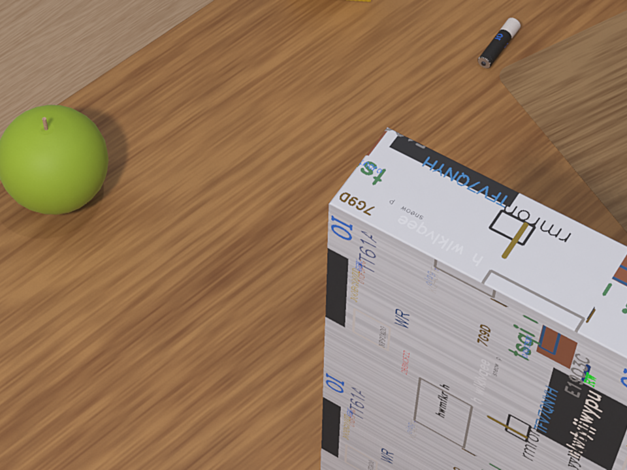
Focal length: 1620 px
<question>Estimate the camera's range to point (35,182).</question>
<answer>Around 101 centimetres</answer>
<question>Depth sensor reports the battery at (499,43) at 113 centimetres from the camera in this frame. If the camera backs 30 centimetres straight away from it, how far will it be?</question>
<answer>143 centimetres</answer>
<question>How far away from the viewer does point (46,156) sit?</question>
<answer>Around 101 centimetres</answer>
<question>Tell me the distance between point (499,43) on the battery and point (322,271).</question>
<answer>Around 22 centimetres</answer>
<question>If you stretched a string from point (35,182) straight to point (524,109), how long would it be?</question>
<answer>Around 34 centimetres</answer>
